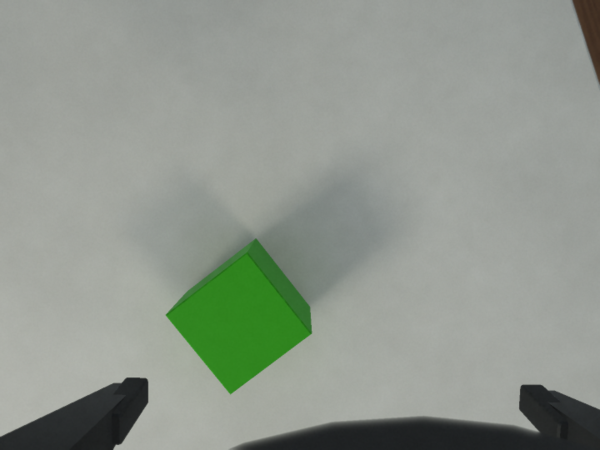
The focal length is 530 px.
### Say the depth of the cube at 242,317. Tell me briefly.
The scene depth at the cube at 242,317 is 22.4 cm.

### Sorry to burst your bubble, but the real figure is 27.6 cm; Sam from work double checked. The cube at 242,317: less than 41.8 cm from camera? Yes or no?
Yes.

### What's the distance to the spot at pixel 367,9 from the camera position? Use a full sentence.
The z-distance from the camera to the spot at pixel 367,9 is 31.2 cm.

